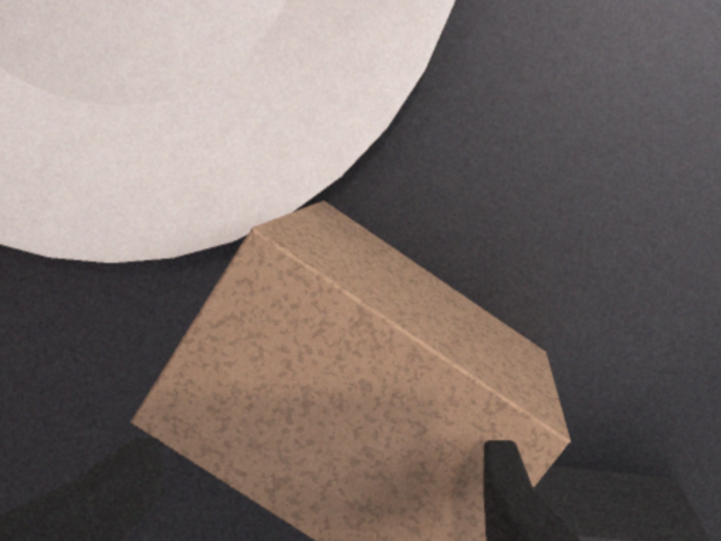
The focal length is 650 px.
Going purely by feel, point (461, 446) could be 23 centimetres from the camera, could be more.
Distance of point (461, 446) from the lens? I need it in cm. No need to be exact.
18 centimetres.

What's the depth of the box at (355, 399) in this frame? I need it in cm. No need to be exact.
18 centimetres.

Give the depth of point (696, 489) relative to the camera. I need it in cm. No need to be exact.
24 centimetres.

